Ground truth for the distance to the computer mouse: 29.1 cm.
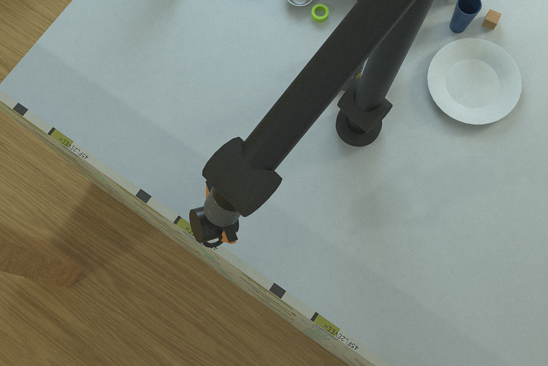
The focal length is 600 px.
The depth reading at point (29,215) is 256.5 cm.
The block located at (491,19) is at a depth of 167.3 cm.
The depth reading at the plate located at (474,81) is 166.1 cm.
